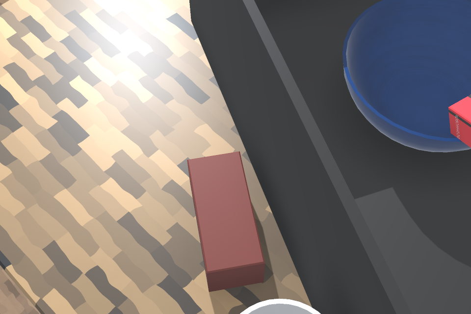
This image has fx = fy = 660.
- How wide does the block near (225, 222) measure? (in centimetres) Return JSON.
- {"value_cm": 4.3}
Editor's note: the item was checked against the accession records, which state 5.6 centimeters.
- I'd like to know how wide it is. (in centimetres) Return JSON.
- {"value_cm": 5.6}
